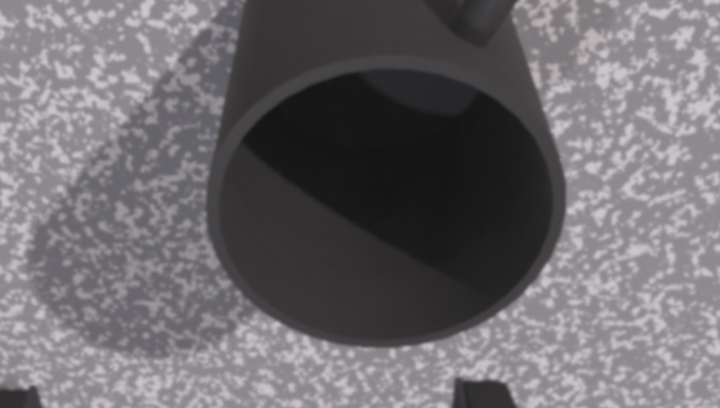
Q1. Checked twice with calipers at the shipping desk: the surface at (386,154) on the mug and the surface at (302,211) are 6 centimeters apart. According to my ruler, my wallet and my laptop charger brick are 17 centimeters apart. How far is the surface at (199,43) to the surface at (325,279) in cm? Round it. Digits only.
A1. 11

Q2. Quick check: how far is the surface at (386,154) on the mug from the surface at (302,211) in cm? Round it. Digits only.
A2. 6

